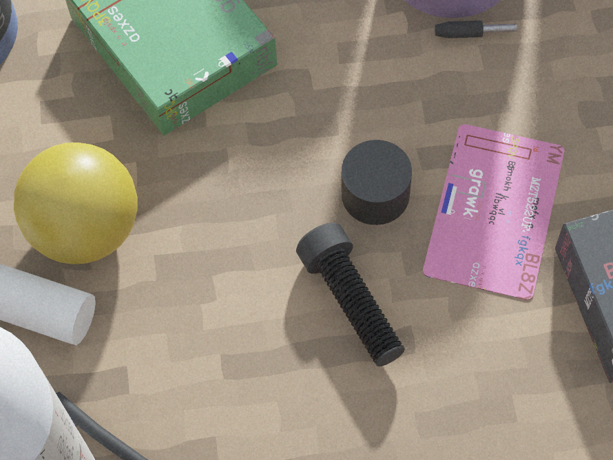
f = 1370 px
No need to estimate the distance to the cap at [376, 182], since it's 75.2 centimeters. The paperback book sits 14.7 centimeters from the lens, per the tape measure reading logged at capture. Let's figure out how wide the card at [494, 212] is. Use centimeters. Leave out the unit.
6.2
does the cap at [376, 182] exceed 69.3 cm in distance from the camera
yes
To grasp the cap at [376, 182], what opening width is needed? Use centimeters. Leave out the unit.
3.8
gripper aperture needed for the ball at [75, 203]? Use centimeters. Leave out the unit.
6.4
